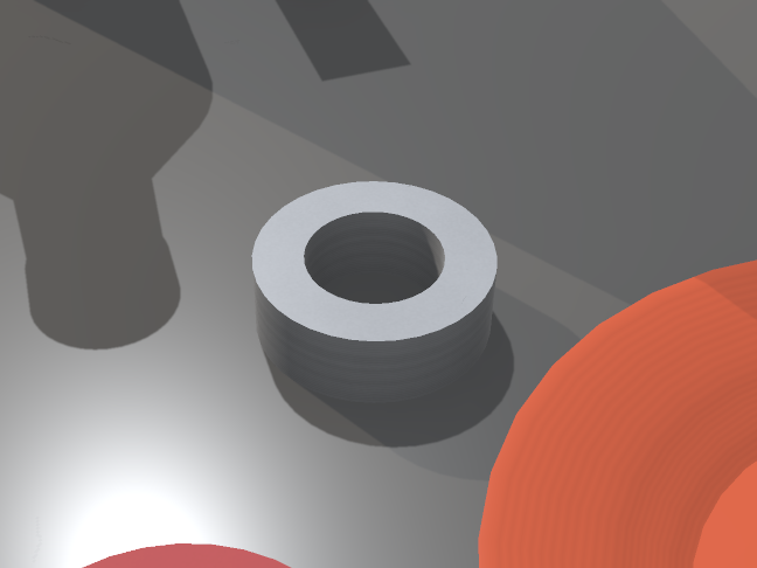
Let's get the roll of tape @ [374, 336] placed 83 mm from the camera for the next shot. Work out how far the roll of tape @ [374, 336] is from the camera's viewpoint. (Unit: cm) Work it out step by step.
Real size ≈ 5.3 cm
Edge pixels: (254, 292), (493, 292)
Apparent size = 493 − 254 = 239 px
Focal length ≈ 1330 px
Depth = focal length × real size ÷ apparent size = 1330 × 5.3 ÷ 239 = 29.5 cm
